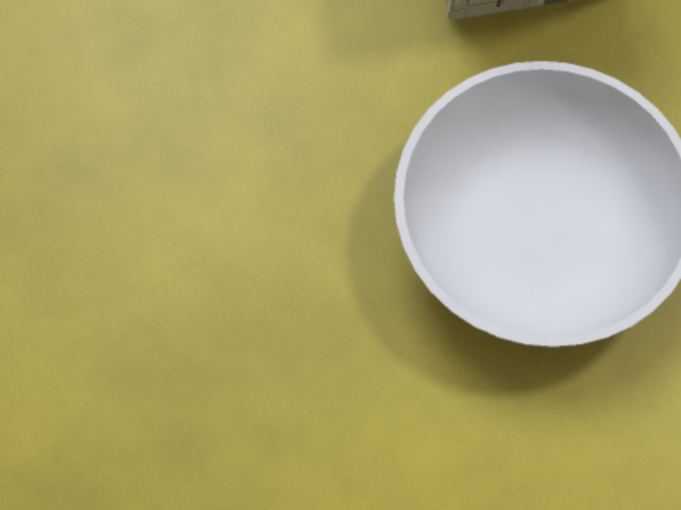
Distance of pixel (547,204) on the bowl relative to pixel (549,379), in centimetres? 6.1
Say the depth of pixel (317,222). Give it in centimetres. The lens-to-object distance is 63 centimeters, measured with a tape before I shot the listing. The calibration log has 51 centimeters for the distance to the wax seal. 63
